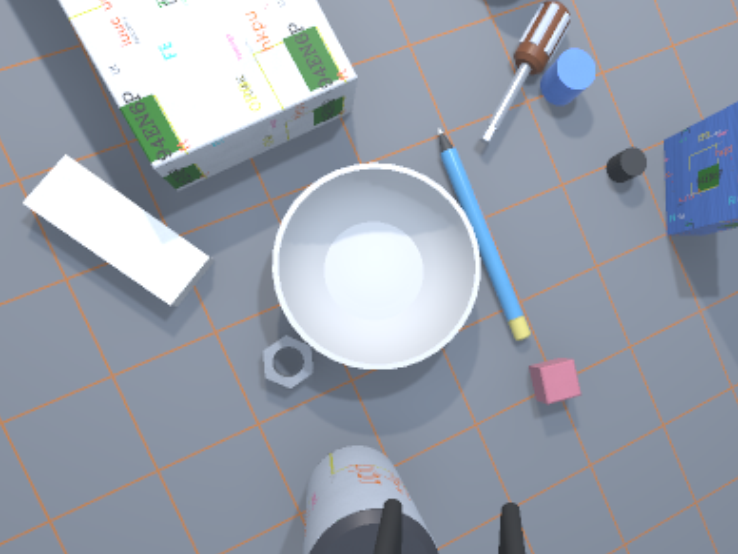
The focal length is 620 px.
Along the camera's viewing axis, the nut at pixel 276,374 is 353 millimeters out.
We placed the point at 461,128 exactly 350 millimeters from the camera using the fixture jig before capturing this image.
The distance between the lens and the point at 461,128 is 350 millimeters.
